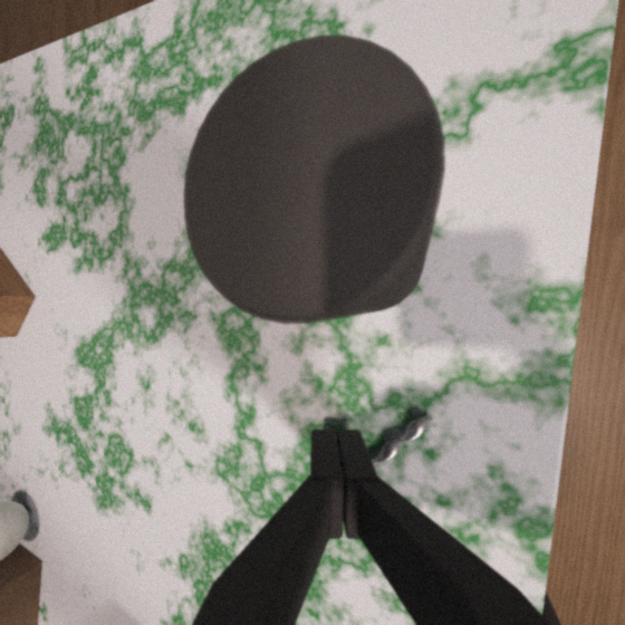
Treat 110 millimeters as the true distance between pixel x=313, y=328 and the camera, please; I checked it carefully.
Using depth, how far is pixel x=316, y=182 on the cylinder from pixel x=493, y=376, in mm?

88

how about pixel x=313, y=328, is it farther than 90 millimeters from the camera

Yes

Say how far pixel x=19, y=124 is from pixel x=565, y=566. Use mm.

1034

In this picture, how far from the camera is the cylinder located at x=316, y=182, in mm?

35

